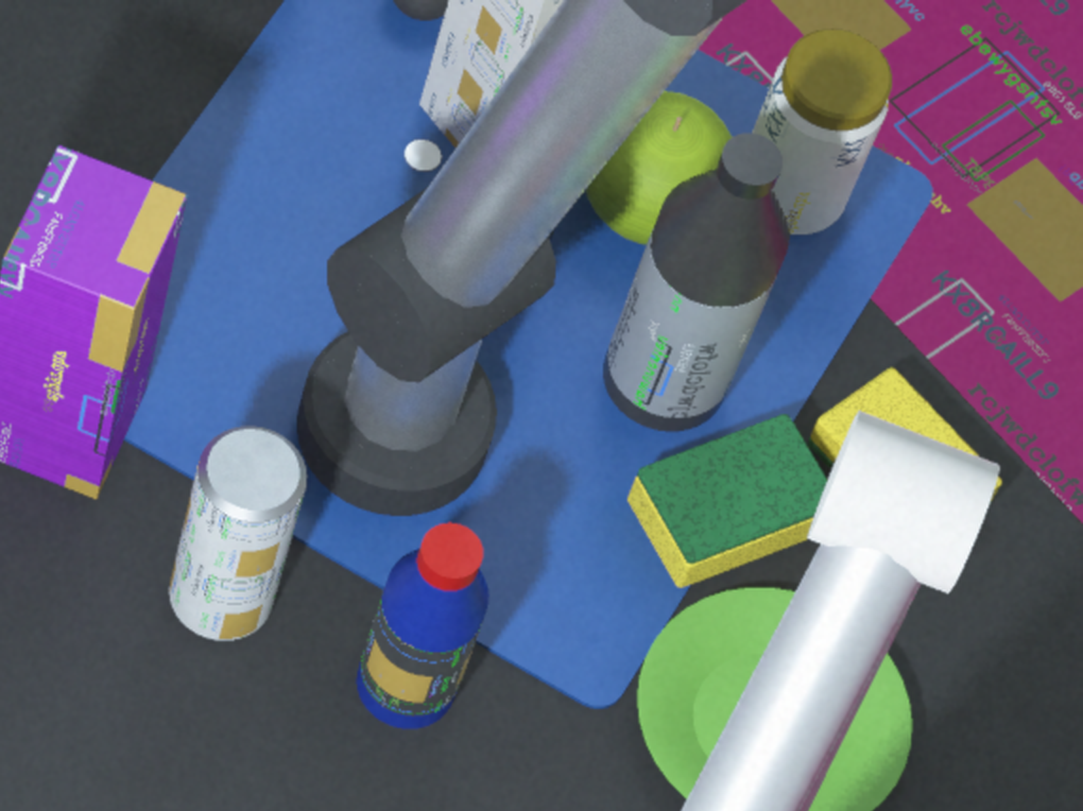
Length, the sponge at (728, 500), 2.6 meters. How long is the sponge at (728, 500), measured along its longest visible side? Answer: It looks closer to 0.1 meters, so I'd double-check that 2.6 meters.
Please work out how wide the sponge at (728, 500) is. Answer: 0.06 meters
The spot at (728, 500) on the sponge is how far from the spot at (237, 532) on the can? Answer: 0.29 meters
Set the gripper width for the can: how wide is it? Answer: 0.05 meters
